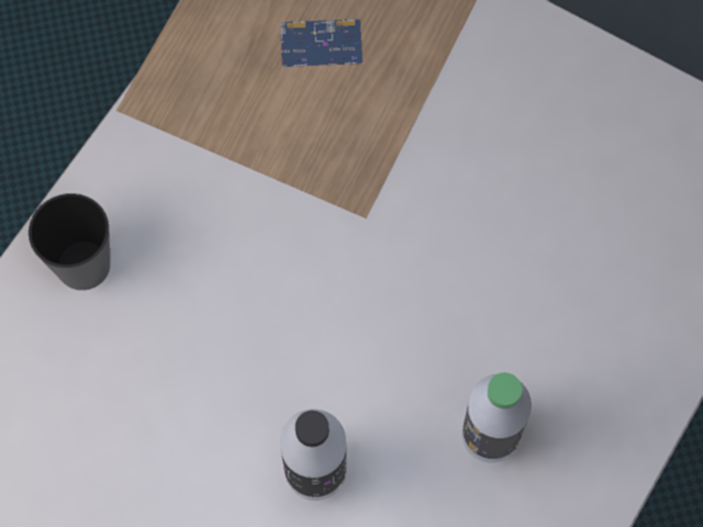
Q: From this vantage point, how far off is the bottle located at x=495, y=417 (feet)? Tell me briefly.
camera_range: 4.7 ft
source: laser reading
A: According to the information above, 4.7 ft.
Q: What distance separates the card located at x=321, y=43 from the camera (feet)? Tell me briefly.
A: Depth: 5.6 ft.
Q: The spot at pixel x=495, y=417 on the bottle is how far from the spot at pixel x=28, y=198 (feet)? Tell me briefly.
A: Straight line: 3.9 ft.
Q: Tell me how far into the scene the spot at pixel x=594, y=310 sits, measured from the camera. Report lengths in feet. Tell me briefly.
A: Depth: 5.3 ft.
